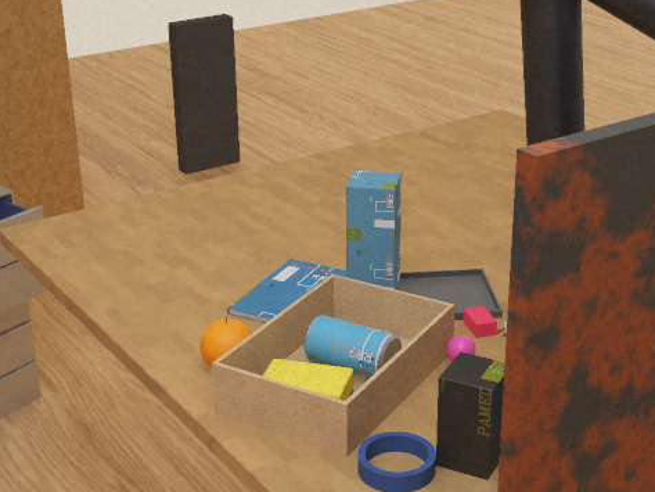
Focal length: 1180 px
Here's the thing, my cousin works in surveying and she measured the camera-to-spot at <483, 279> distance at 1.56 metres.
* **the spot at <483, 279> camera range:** 1.56 metres
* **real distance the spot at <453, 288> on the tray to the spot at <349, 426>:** 0.4 metres
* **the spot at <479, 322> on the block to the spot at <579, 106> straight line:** 0.34 metres
